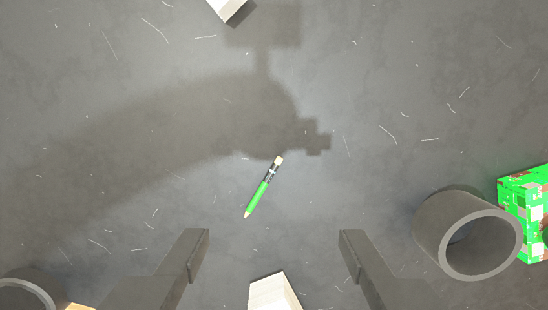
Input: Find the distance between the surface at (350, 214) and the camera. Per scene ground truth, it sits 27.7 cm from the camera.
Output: 27.7 cm
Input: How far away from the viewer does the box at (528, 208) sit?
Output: Around 24.3 cm
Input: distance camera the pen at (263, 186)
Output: Around 25.6 cm
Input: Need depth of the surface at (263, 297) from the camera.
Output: Around 27.1 cm
